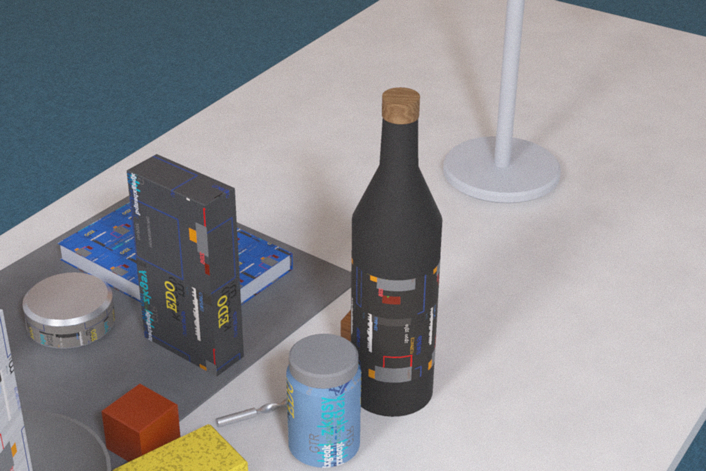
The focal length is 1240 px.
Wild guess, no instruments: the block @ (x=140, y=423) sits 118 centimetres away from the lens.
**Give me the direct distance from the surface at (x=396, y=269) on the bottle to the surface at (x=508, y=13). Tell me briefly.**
Around 44.3 centimetres.

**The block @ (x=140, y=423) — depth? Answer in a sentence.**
Its depth is about 102.9 centimetres.

